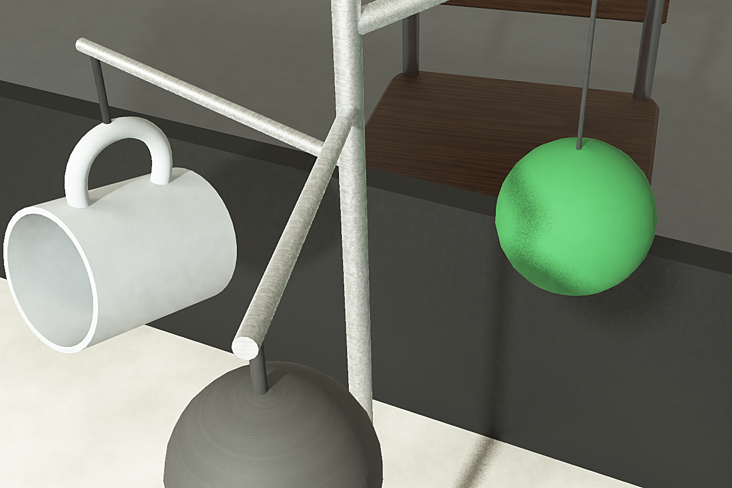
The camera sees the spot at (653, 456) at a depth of 64.5 cm.
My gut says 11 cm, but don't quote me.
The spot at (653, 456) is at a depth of 64.5 cm.
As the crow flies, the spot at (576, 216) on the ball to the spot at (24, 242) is 26.1 cm.
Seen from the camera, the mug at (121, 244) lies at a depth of 46.6 cm.
